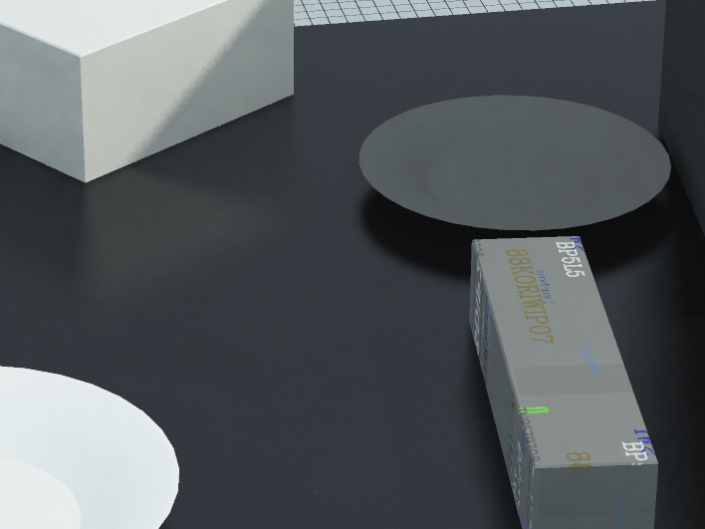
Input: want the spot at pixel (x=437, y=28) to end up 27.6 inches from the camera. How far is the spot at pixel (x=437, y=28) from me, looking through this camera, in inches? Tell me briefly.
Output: Estimated at 57.4 inches.
